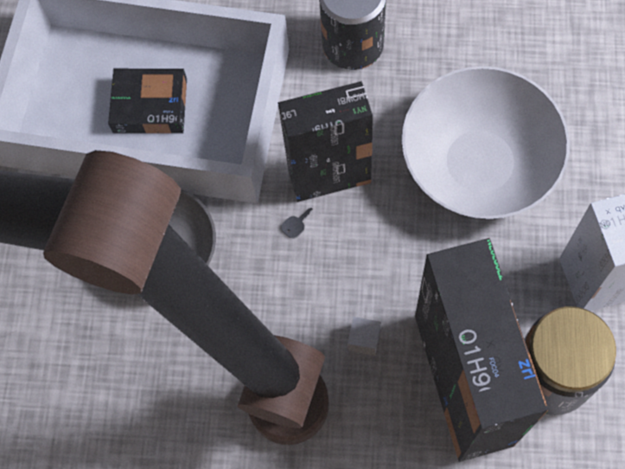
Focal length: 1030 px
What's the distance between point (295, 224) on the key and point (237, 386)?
19.1 centimeters
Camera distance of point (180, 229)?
115.7 centimeters
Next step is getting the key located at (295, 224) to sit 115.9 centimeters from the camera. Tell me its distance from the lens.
115.4 centimeters
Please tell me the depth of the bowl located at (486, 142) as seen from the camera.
117.8 centimeters
